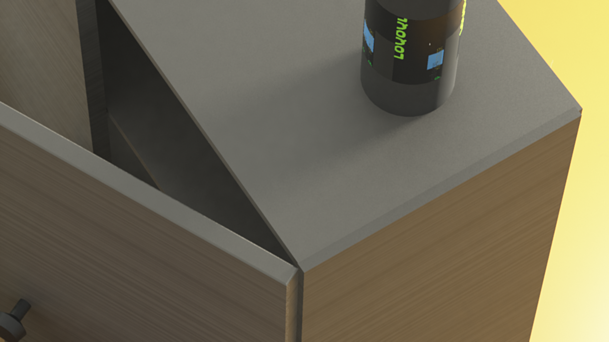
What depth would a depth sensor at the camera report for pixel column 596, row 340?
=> About 6.9 ft.
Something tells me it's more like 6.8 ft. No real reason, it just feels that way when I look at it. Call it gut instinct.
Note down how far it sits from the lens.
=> About 6.9 ft.
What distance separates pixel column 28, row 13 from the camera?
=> About 5.8 ft.
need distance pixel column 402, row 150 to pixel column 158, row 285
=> About 0.6 ft.
